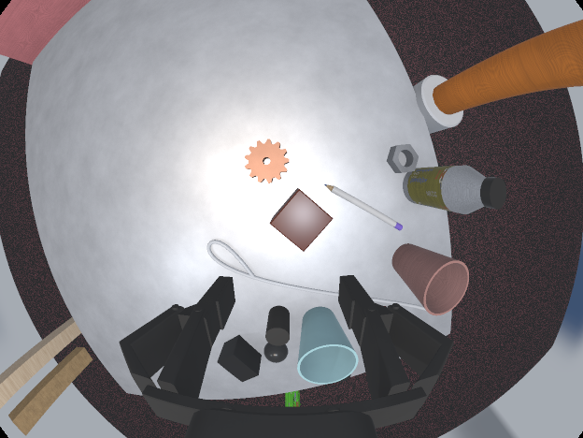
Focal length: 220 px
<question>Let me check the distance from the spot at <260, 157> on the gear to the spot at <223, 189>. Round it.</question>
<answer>Approximately 3 inches.</answer>
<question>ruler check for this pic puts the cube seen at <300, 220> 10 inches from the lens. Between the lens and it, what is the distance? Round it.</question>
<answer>10 inches.</answer>
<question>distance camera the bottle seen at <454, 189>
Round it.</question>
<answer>Approximately 7 inches.</answer>
